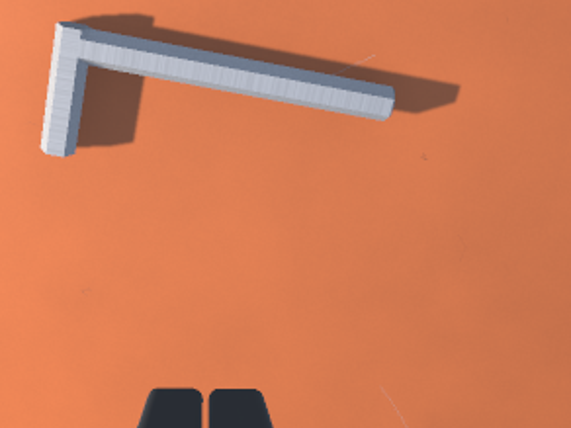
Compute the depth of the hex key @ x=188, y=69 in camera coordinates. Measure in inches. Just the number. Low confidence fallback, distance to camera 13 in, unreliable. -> 7.3
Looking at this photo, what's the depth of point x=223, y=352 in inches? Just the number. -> 8.9
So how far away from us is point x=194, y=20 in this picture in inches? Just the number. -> 7.4
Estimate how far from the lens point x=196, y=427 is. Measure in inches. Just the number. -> 3.5
